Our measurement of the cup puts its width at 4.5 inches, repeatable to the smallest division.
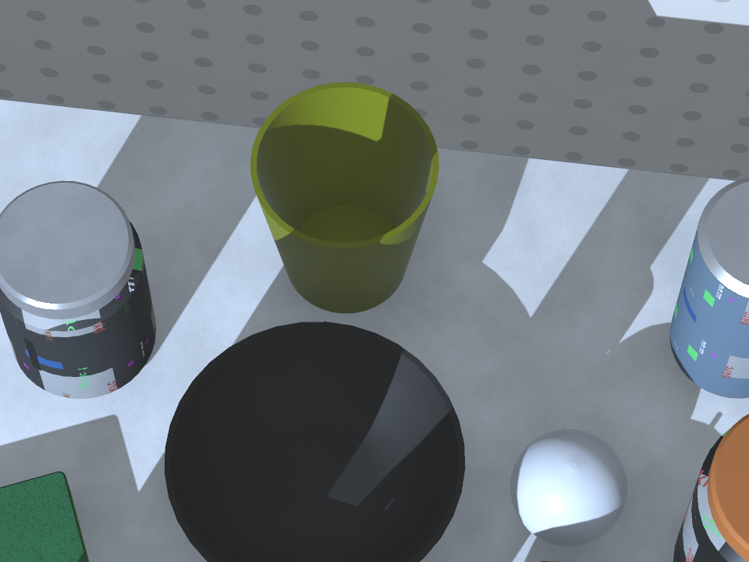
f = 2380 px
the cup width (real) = 4.5 inches
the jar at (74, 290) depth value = 57.2 inches
